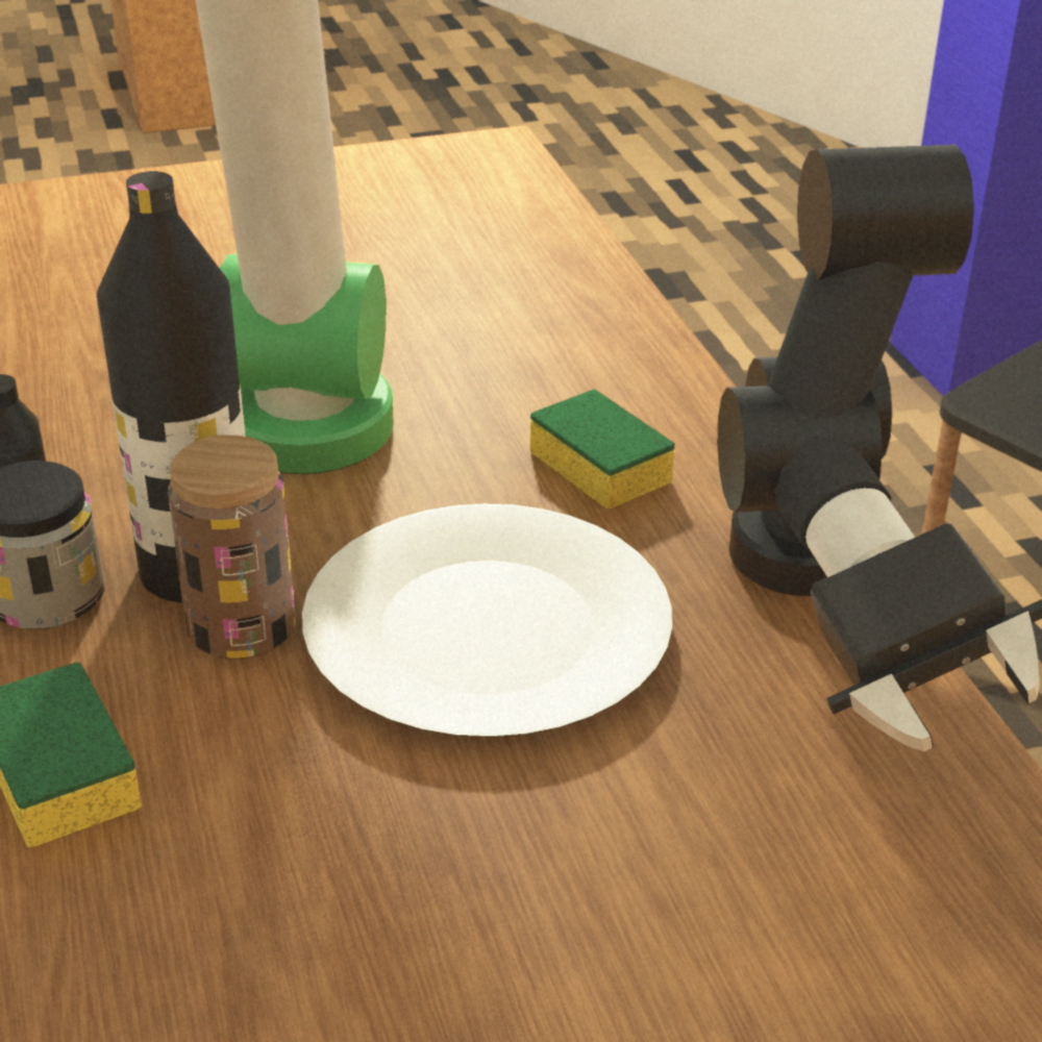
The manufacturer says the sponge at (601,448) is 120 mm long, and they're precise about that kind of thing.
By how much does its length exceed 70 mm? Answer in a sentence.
That would be 50 mm.
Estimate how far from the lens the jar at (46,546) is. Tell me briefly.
Depth: 1186 mm.
